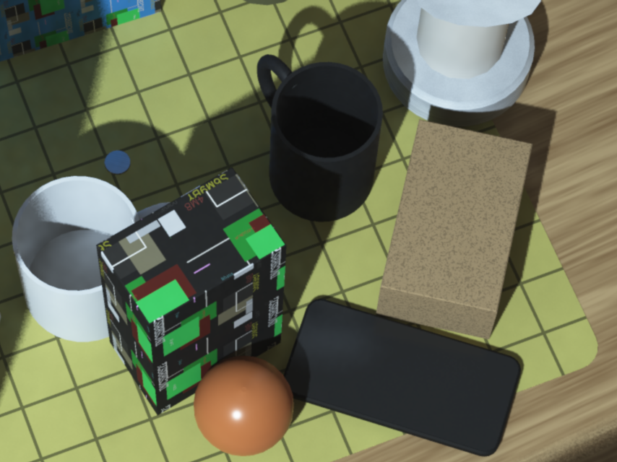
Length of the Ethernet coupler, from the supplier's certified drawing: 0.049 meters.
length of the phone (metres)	0.15
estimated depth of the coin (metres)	1.62
